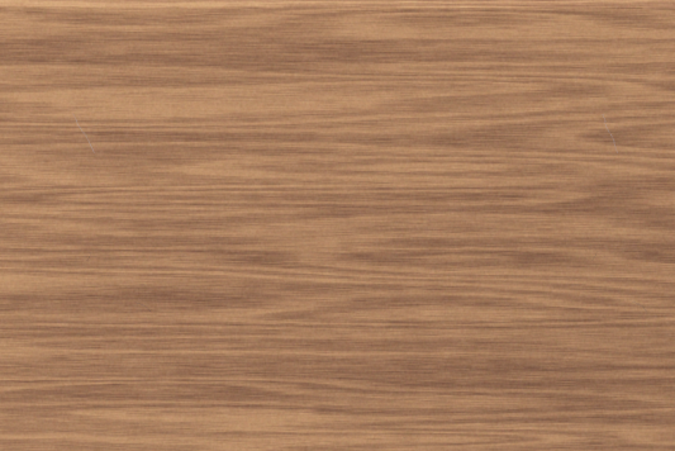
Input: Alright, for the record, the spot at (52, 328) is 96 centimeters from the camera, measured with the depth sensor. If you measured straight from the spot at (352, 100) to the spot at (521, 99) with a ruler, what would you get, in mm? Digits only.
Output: 63
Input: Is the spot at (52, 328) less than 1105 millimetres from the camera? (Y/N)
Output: Y.
